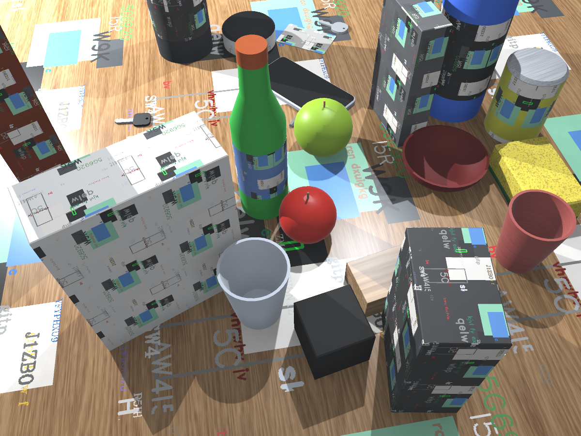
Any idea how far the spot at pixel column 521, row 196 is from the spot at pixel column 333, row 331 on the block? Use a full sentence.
The distance from the spot at pixel column 333, row 331 on the block to the spot at pixel column 521, row 196 is 256 millimetres.

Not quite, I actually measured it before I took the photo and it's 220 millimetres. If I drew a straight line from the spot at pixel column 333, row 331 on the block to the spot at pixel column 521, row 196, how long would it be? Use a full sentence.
The straight-line distance between the spot at pixel column 333, row 331 on the block and the spot at pixel column 521, row 196 is 220 millimetres.

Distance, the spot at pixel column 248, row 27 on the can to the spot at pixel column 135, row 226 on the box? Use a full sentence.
Measured in 3D, the distance from the spot at pixel column 248, row 27 on the can to the spot at pixel column 135, row 226 on the box is 433 millimetres.

